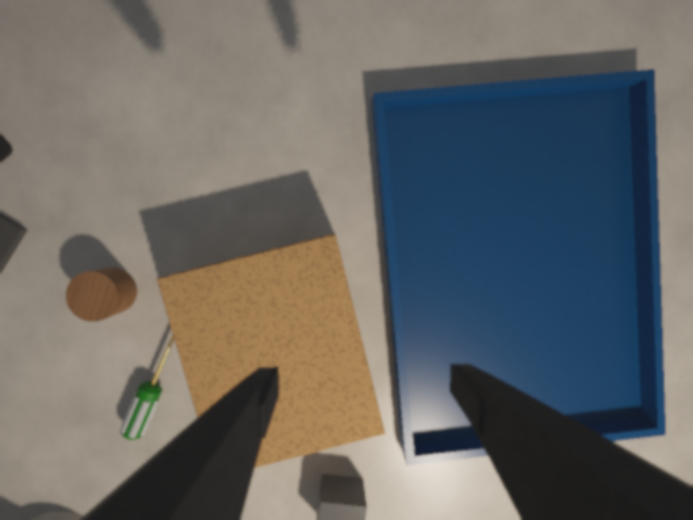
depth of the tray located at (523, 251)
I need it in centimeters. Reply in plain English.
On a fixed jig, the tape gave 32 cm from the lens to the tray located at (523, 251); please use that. That's 32 cm.
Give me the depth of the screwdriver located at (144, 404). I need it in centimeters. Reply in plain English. 30.1 cm.
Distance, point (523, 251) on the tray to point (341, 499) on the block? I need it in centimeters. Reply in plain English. I get 23.9 cm.
